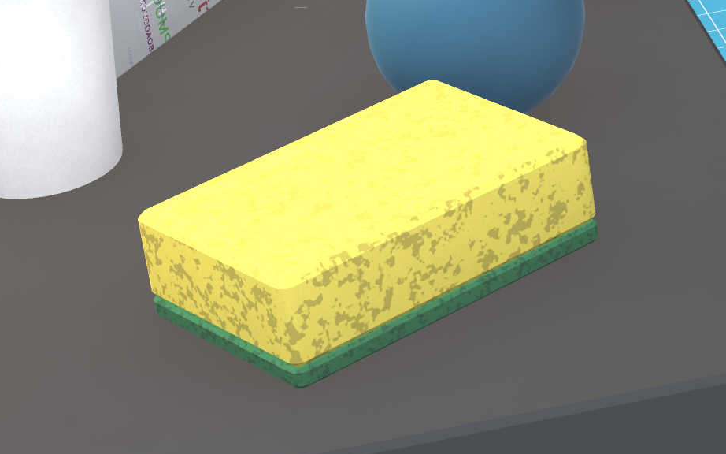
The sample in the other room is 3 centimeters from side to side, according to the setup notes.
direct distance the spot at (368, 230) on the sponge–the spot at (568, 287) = 6.2 centimeters
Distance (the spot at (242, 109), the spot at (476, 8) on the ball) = 11 centimeters
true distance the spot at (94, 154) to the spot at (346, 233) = 15.1 centimeters
